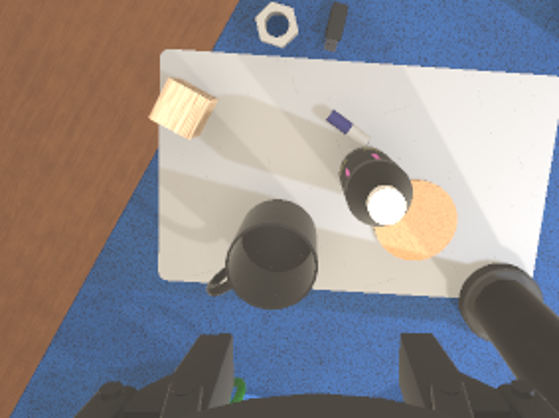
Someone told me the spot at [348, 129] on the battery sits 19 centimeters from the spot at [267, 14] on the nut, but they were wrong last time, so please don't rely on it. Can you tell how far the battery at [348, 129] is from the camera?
48.1 centimeters
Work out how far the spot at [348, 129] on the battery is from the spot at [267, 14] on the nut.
14 centimeters
